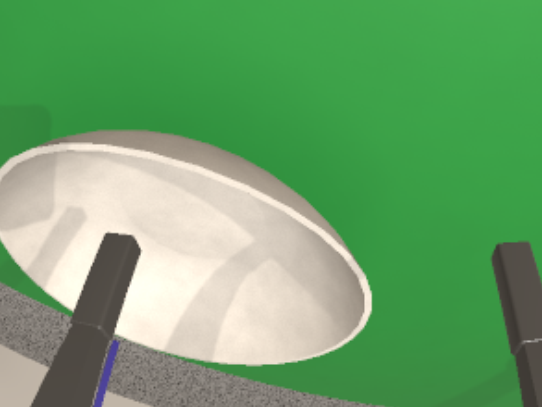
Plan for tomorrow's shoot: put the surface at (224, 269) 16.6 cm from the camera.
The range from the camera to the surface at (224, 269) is 26.3 cm.
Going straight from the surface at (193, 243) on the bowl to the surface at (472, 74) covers 16.9 cm.
